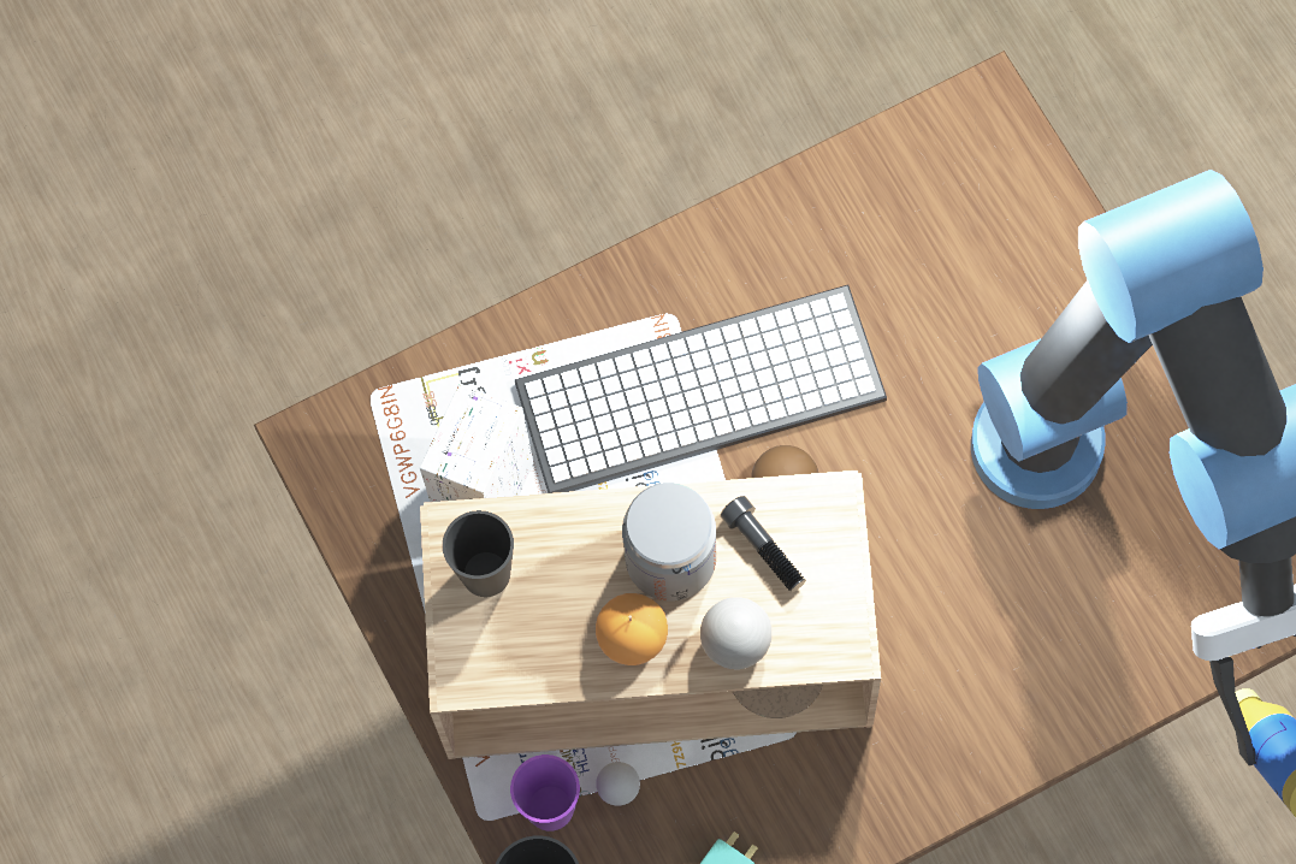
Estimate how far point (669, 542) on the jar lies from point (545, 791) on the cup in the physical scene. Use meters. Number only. 0.35
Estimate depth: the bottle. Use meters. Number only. 2.55
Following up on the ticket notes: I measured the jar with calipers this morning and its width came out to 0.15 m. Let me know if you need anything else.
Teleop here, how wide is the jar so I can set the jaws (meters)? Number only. 0.15
